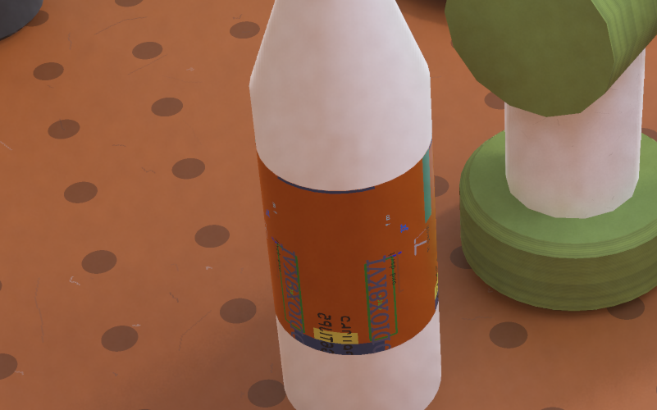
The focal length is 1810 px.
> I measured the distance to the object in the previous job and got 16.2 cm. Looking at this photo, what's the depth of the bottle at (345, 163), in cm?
58.3 cm.
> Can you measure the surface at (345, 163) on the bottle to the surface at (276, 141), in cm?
2.4 cm.
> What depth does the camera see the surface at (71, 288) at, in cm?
73.6 cm.
